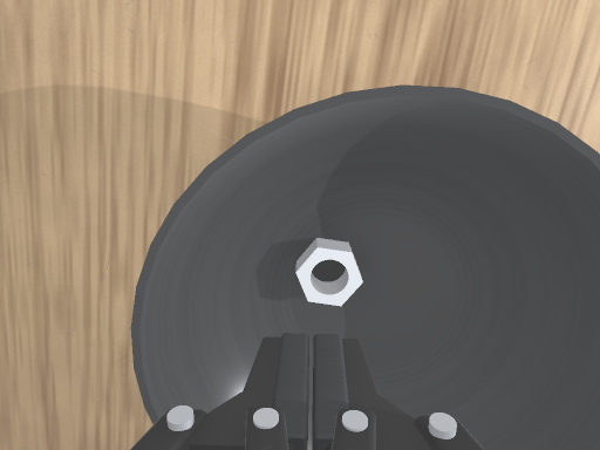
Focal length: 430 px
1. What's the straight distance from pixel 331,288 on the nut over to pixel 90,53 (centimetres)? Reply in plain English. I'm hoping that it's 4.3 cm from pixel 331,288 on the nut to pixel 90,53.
Estimated: 14.3 cm.
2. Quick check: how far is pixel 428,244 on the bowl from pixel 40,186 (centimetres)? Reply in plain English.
My estimate is 17.8 cm.
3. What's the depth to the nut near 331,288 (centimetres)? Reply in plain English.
19.3 cm or so.
